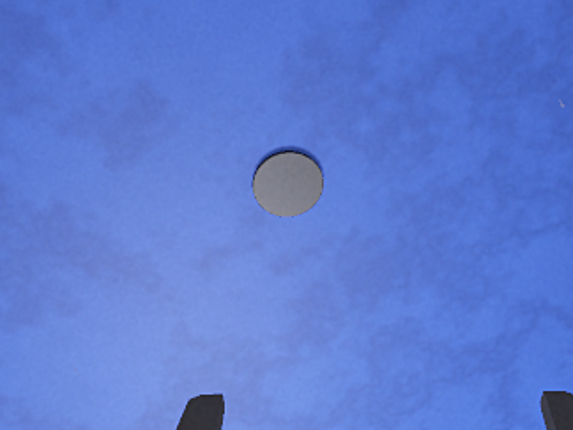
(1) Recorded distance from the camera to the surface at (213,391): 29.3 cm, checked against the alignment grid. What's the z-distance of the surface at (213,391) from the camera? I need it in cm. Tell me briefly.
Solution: The depth is 29.3 cm.
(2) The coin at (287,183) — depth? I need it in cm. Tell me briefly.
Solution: Depth: 24.8 cm.
